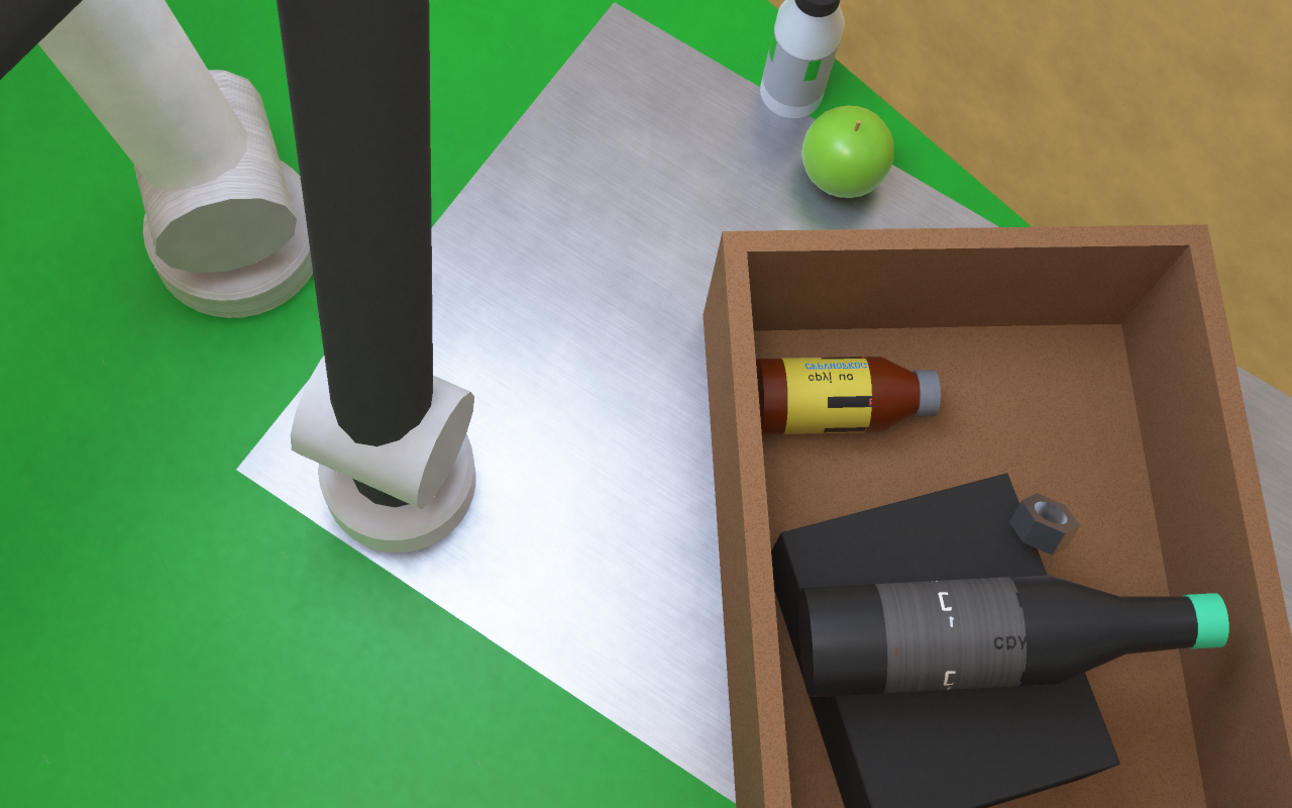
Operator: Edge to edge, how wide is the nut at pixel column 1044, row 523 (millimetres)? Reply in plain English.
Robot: Approximately 35mm.
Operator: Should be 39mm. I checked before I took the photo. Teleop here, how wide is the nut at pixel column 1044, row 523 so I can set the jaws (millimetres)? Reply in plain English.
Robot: That's given as 39mm.
